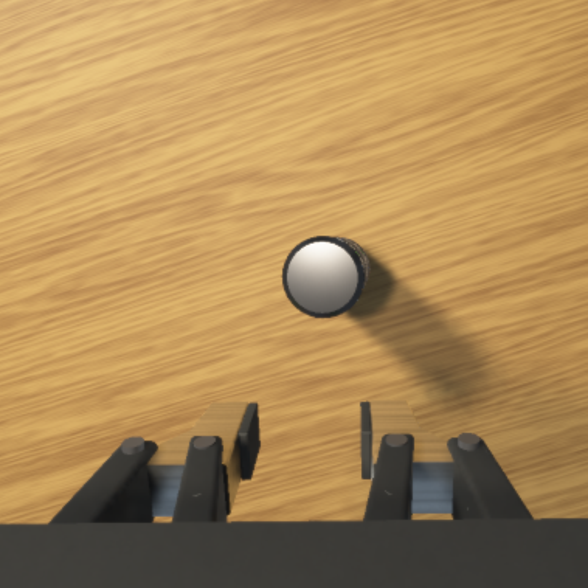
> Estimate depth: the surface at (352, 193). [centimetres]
49.3 centimeters
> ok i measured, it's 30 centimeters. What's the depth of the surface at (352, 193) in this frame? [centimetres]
30 centimeters
